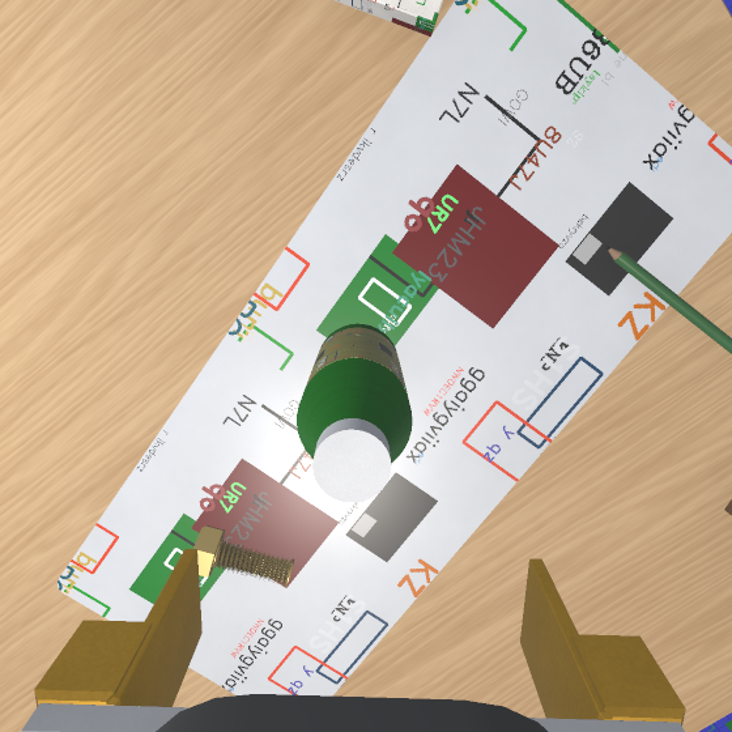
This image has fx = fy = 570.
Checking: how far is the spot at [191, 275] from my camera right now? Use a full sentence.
Relative to the camera, the spot at [191, 275] sits at a depth of 0.368 meters.
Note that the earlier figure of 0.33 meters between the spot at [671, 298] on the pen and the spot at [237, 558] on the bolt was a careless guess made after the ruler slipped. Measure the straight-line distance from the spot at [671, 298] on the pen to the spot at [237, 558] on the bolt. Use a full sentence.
In the real scene, the spot at [671, 298] on the pen and the spot at [237, 558] on the bolt are separated by 0.333 meters, point to point.
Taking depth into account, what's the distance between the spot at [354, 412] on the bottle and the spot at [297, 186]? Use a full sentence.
Measured in 3D, the distance from the spot at [354, 412] on the bottle to the spot at [297, 186] is 0.181 meters.
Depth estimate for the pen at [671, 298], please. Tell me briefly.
The pen at [671, 298] is at a depth of 0.363 meters.
